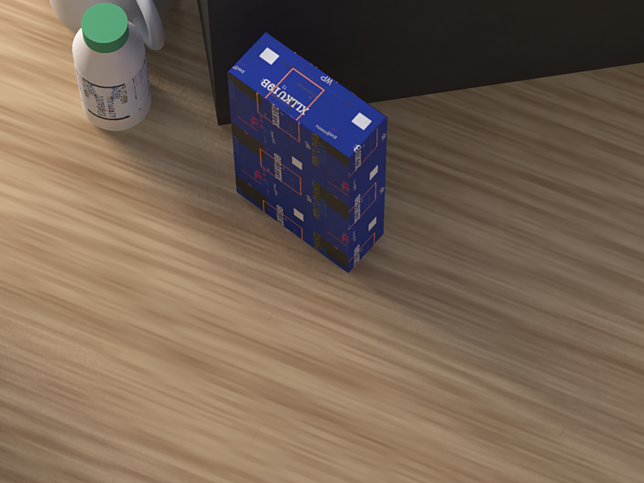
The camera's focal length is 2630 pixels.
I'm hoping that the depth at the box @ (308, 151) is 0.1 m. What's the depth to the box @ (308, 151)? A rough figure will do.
1.6 m
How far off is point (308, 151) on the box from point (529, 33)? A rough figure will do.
0.2 m
